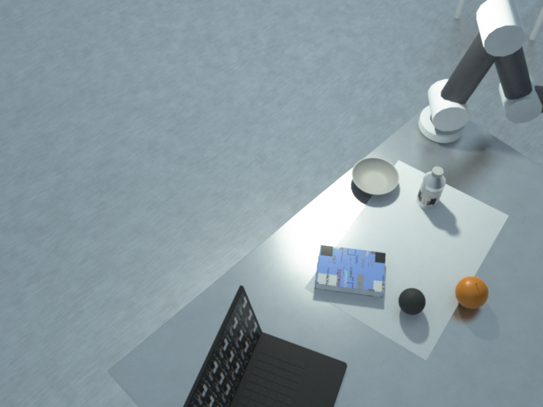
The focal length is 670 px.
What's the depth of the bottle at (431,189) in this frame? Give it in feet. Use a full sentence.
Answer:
The camera sees the bottle at (431,189) at a depth of 6 ft.
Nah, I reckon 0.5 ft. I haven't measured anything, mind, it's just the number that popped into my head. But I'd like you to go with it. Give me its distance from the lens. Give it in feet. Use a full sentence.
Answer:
The camera is separated from the bottle at (431,189) by 6 ft.
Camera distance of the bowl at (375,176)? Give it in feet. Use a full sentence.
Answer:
The bowl at (375,176) is at a depth of 6.4 ft.
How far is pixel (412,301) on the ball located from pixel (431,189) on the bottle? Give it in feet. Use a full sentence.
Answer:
In the real scene, pixel (412,301) on the ball and pixel (431,189) on the bottle are separated by 1.1 ft, point to point.
